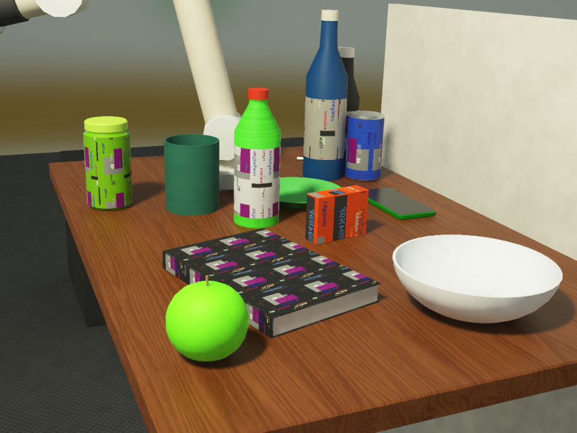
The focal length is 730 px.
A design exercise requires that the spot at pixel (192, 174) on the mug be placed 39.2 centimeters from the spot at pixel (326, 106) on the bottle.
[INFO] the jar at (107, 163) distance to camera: 110.6 centimeters
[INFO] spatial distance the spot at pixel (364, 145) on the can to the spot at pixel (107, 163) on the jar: 46.4 centimeters
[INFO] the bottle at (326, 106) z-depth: 129.3 centimeters
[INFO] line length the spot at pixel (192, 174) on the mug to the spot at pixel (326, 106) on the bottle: 31.3 centimeters
